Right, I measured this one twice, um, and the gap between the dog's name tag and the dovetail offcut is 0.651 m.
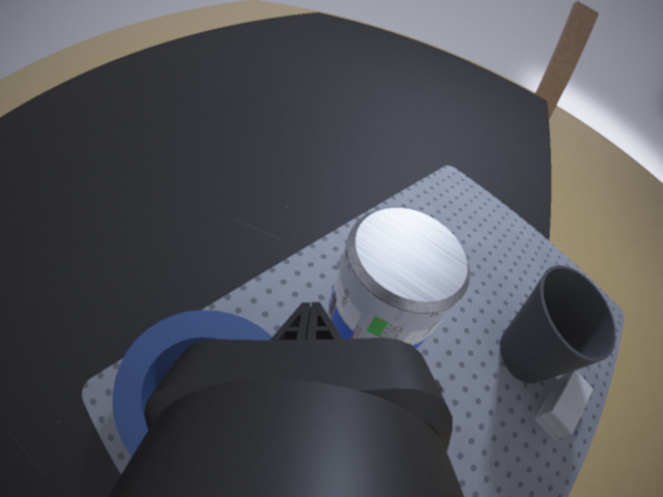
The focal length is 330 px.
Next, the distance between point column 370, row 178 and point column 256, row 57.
0.476 m.
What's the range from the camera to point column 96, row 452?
0.159 m.
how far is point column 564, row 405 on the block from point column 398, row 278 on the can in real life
0.207 m.
